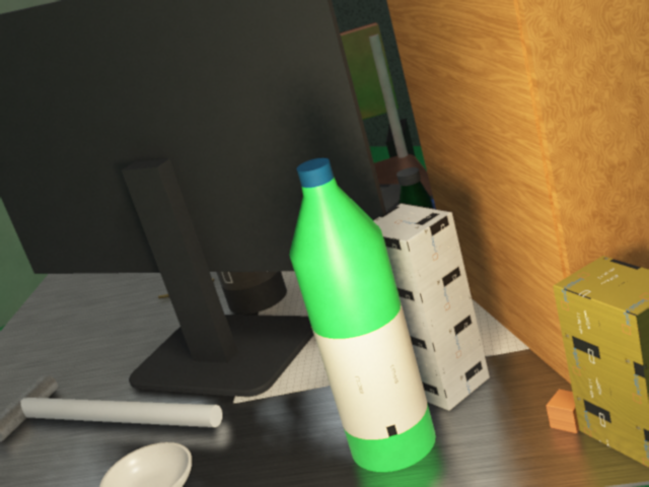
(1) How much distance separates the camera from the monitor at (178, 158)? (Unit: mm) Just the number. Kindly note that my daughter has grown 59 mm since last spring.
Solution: 1066
